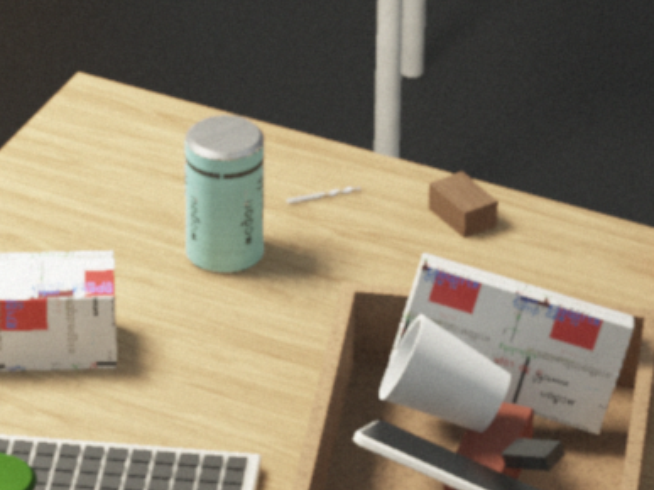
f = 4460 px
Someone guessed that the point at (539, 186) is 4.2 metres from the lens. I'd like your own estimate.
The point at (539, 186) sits 5.27 metres from the camera.
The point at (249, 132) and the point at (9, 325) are 0.27 metres apart.
